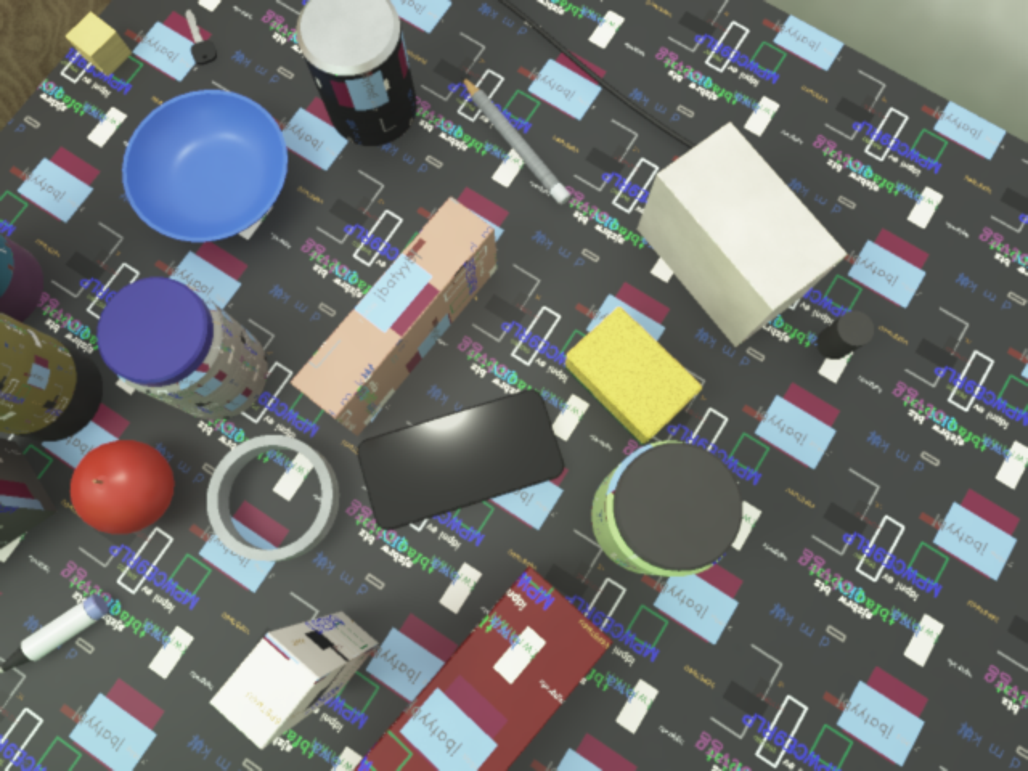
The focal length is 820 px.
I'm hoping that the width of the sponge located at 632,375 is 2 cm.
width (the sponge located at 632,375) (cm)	8
